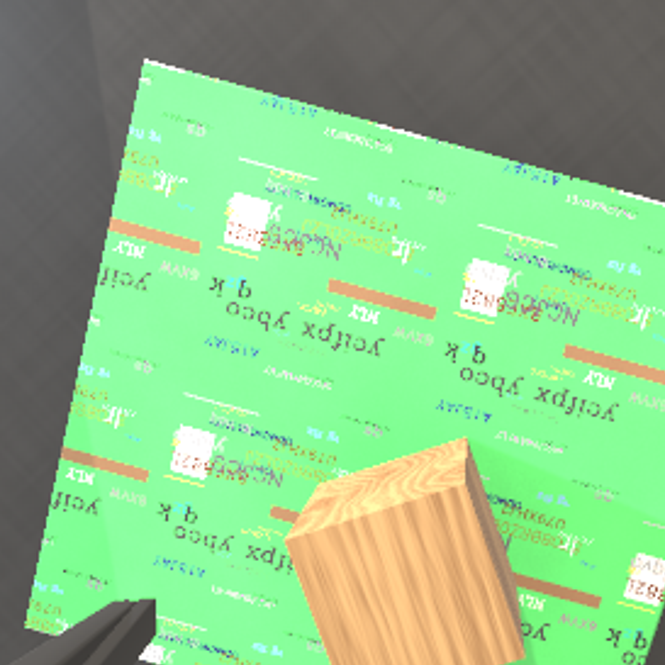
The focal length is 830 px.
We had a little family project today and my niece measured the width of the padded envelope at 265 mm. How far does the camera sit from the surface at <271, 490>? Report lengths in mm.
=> Approx. 249 mm
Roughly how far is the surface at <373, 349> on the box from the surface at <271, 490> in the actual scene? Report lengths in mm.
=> Approx. 53 mm
